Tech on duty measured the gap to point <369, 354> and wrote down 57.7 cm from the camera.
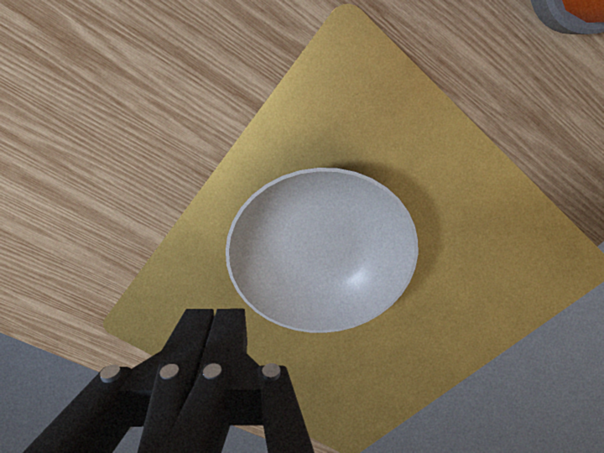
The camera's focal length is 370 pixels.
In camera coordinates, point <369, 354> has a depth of 57.7 cm.
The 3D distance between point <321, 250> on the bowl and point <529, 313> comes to 32.6 cm.
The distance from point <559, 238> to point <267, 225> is 38 cm.
